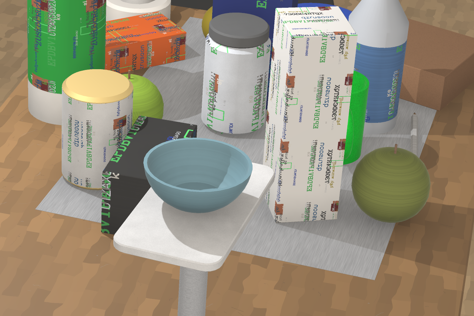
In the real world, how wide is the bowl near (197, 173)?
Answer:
roughly 9 cm
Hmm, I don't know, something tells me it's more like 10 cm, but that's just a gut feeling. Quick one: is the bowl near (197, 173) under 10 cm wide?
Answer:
yes
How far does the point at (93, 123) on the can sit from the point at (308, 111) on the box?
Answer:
roughly 22 cm
